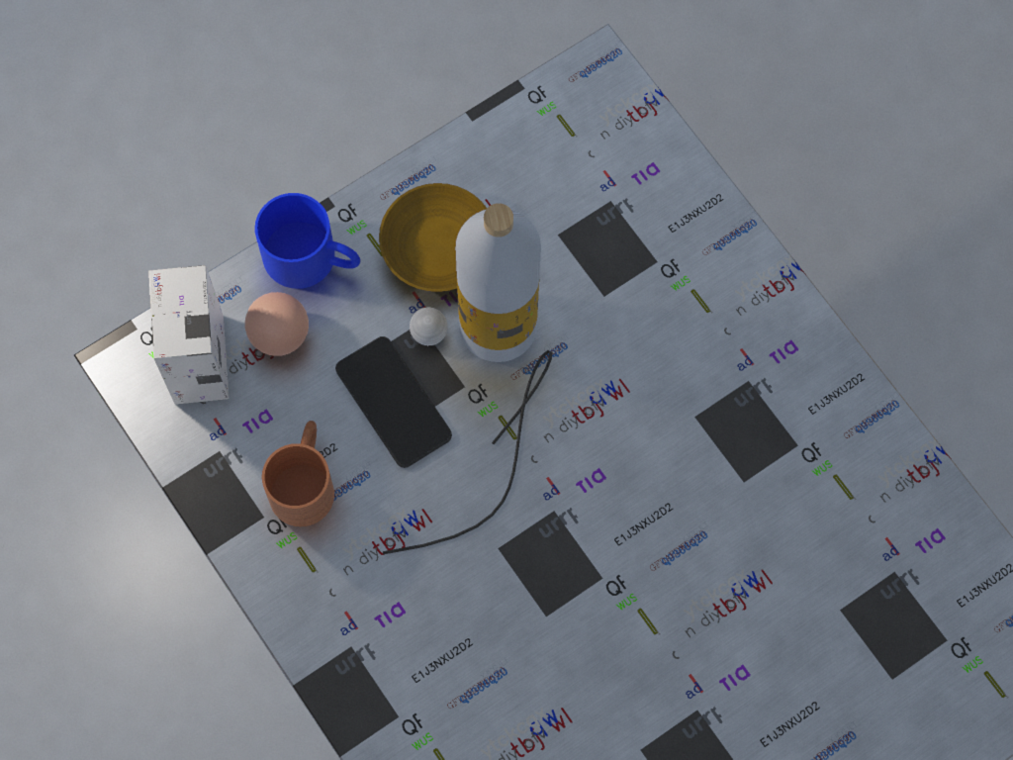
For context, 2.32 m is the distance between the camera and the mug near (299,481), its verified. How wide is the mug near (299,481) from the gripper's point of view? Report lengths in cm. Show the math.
Depth = 232.0 cm (your figure)
Edges: (263, 486), (328, 467)
Span in pixels = √((328 − 263)² + (486 − 467)²) = 68 px
Focal length ≈ 2120 px
Physical span = depth × span in pixels / focal length = 232.0 × 68 / 2120 = 7.4 cm
